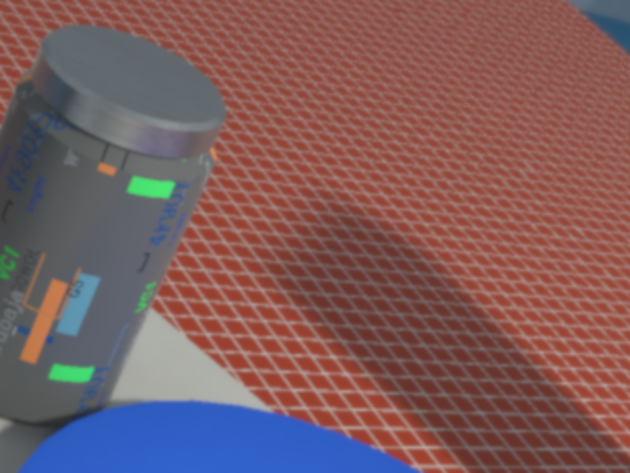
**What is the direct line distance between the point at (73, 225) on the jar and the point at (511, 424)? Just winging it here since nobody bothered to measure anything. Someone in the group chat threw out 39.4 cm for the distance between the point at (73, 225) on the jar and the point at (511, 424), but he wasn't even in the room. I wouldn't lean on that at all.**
28.8 cm

